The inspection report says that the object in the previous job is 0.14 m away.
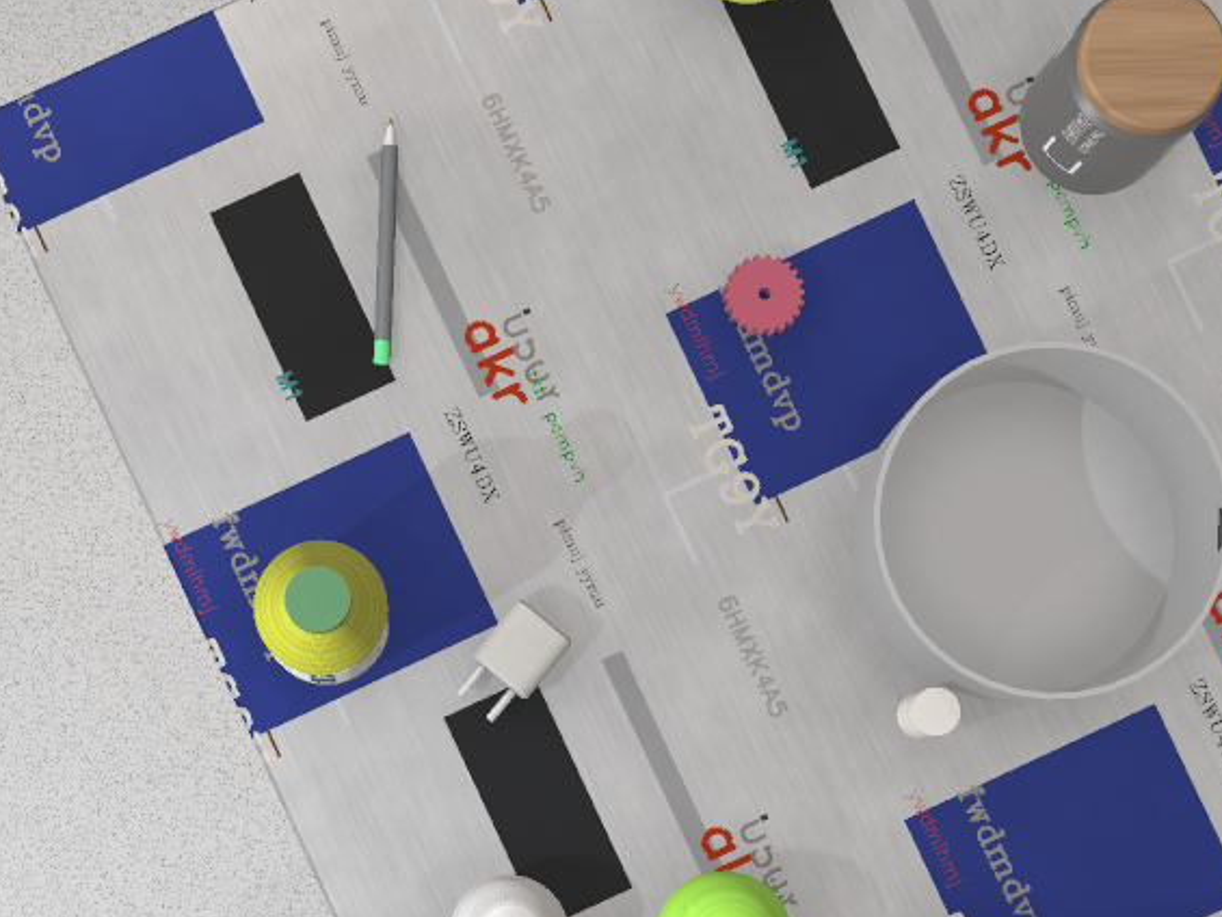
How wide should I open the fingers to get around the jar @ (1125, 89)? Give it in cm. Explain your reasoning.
Depth ~ 143.2 cm
Edge pixels: (1070, 36), (1178, 143)
Span in pixels = sqrt((1178 - 1070)**2 + (143 - 36)**2) = 152 px
Focal length ~ 3090 px
Real span = depth * span in pixels / focal length = 143.2 * 152 / 3090 = 7.0 cm
